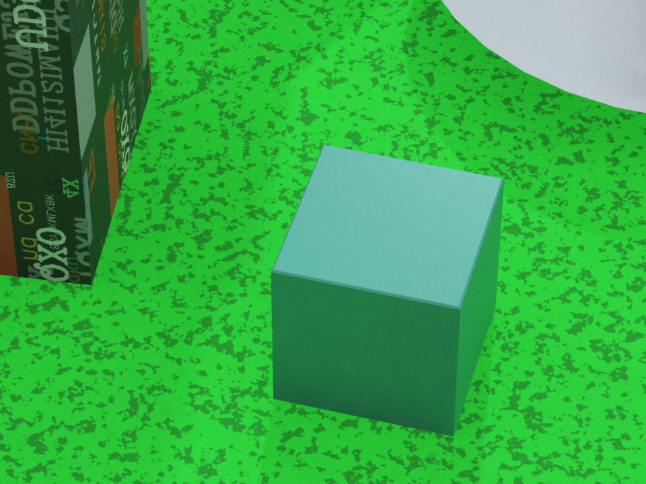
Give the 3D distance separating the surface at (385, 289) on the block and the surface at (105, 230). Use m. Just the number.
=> 0.118
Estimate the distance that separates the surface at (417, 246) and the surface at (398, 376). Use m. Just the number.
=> 0.037
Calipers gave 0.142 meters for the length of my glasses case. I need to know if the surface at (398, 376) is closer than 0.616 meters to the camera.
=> No
